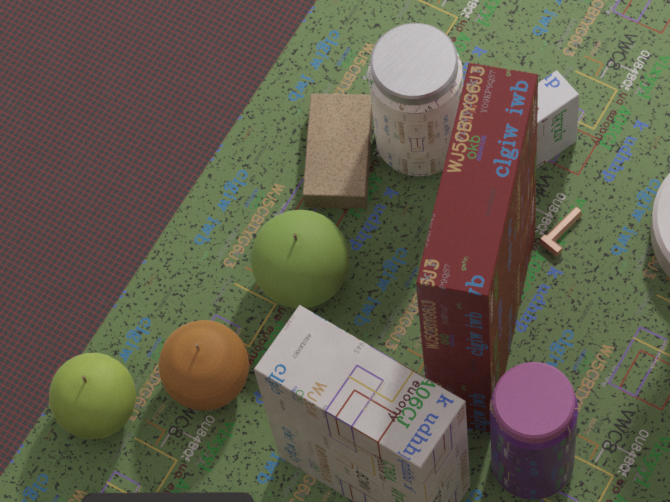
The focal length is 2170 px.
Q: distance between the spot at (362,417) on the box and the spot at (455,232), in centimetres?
I'd say 16 cm.
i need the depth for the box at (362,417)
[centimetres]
Its depth is about 162 cm.
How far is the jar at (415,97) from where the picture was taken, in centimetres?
Somewhere near 179 cm.
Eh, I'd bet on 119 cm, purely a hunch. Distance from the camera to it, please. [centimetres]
Approximately 179 cm.
